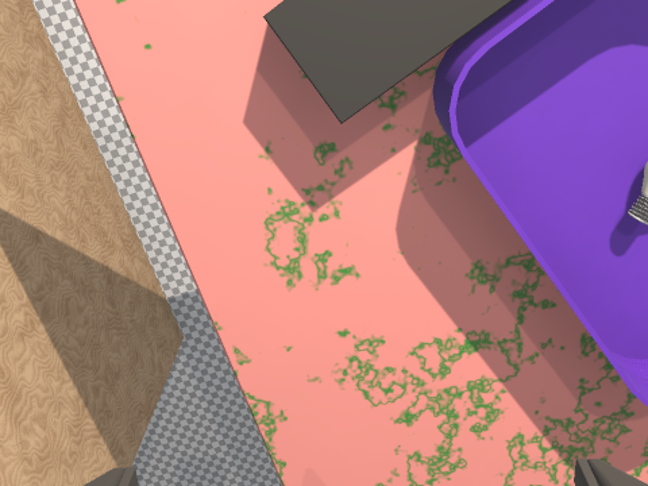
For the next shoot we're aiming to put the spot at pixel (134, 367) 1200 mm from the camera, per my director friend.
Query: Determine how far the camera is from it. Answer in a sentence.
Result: The depth is 1136 mm.
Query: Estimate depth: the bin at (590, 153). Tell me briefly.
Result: 397 mm, roughly.
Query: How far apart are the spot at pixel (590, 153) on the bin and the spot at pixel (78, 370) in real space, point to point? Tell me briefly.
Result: Estimated: 777 mm.
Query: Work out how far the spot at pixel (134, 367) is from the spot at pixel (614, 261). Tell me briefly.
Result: approx 878 mm
